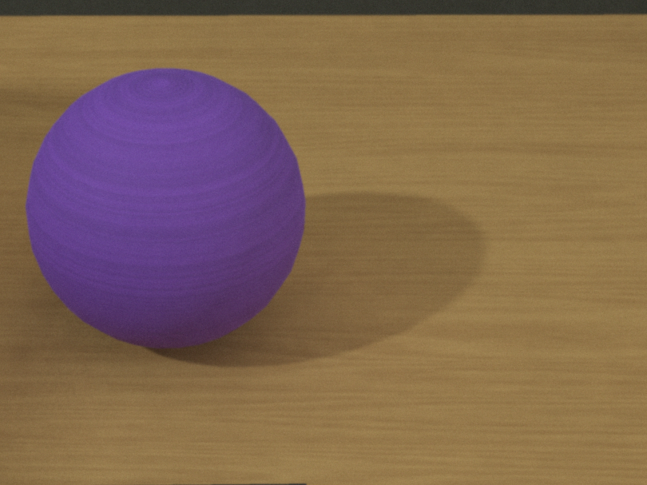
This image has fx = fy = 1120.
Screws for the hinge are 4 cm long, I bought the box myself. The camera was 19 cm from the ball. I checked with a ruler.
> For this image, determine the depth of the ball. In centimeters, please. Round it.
That's 19 cm.
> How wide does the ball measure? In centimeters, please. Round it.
5 cm wide.
